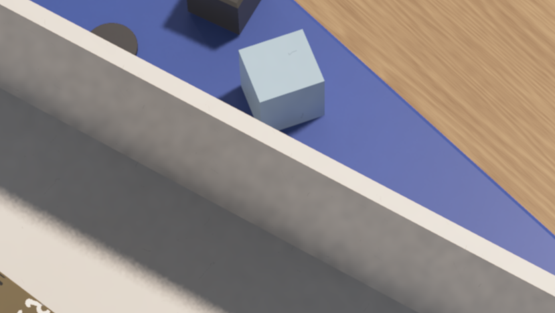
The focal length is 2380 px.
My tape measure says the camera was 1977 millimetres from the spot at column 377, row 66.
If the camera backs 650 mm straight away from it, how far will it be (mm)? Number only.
2627
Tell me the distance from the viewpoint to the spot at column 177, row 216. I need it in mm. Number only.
875
